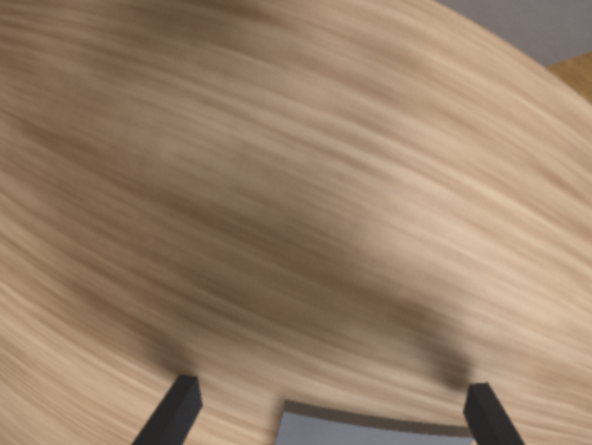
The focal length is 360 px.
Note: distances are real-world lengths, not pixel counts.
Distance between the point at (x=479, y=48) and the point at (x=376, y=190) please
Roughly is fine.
roughly 6 cm
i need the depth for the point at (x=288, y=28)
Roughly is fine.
roughly 10 cm
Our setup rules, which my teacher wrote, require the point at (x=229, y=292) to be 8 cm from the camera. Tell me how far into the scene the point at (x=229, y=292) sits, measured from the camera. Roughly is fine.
roughly 11 cm
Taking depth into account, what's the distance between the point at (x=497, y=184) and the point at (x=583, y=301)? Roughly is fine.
roughly 6 cm
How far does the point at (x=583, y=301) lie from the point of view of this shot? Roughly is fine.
roughly 10 cm
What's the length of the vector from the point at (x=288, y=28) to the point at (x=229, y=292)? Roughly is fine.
roughly 8 cm
